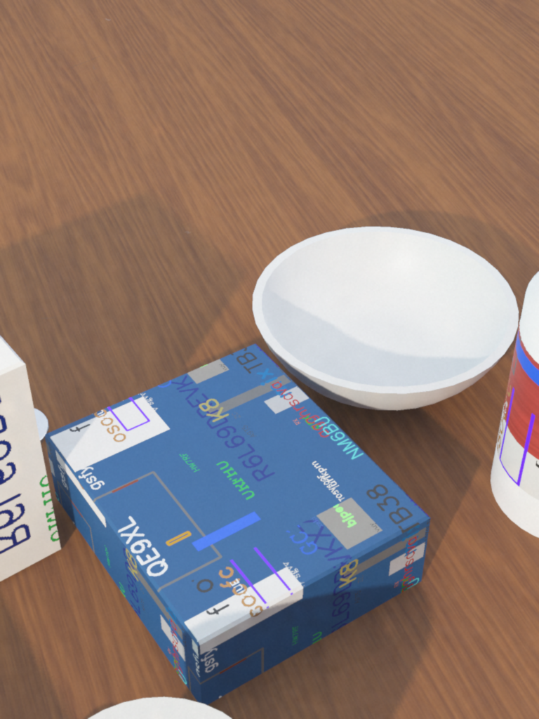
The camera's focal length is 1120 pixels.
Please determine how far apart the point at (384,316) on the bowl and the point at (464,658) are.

Around 14cm

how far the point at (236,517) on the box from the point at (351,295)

Around 13cm

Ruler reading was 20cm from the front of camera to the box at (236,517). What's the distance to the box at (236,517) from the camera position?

20cm

